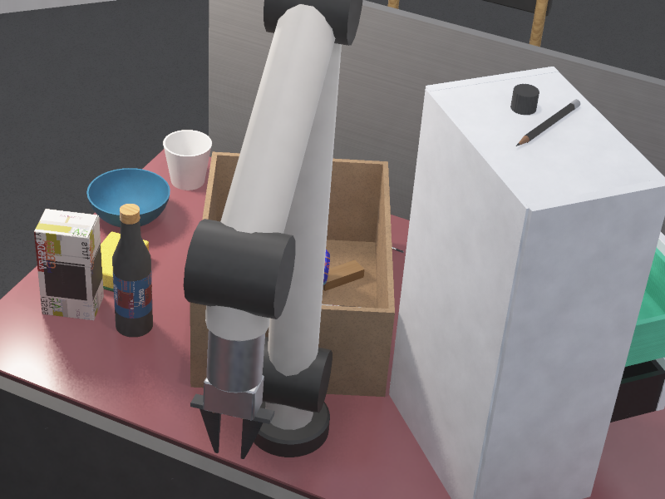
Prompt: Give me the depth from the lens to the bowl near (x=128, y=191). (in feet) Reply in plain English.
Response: Maybe 7.8 feet.

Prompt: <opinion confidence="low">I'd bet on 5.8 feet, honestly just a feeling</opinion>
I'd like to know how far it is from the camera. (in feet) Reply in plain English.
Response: 7.8 feet or so.

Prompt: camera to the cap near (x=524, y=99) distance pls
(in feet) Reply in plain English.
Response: About 5.4 feet from the camera.

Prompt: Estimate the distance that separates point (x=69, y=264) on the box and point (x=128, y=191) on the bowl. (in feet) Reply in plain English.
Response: About 1.2 feet.

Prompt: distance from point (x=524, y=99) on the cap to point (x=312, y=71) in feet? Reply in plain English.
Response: Roughly 1 foot.

